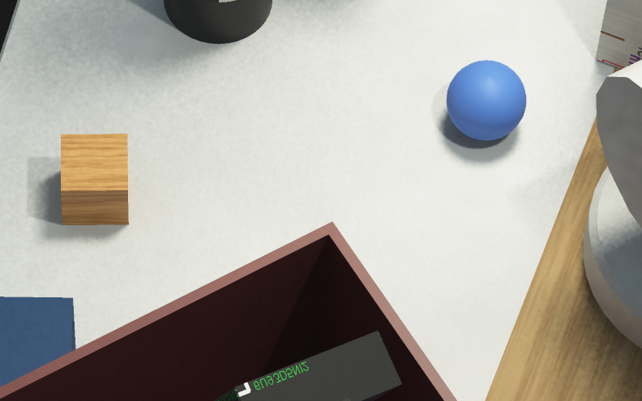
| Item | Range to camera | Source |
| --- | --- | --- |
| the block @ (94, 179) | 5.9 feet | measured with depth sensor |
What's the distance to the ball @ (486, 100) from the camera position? 6 feet
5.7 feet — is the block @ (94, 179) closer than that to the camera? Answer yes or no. no
